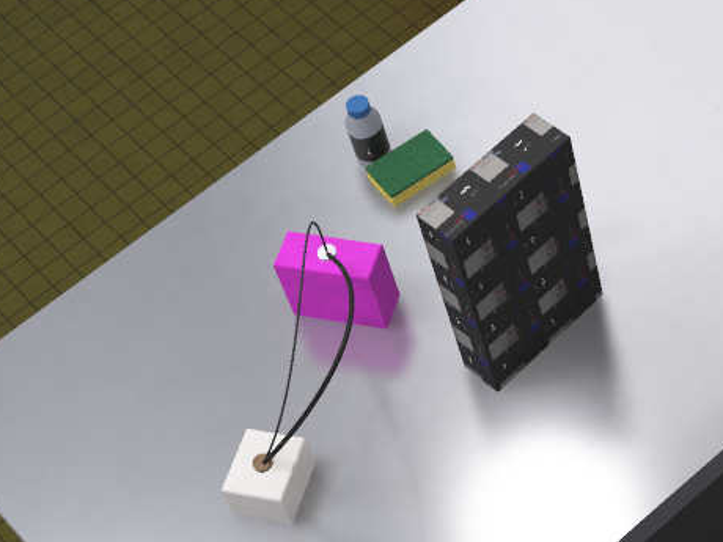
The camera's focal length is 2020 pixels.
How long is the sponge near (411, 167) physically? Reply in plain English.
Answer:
About 0.1 metres, I think.
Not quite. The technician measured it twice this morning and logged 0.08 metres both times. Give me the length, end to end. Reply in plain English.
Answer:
It's 0.08 metres long.
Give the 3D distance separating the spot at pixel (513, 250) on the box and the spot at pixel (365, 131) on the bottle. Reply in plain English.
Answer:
It comes to 0.32 metres.
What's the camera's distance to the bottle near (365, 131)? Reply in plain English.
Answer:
The depth is 2.02 metres.
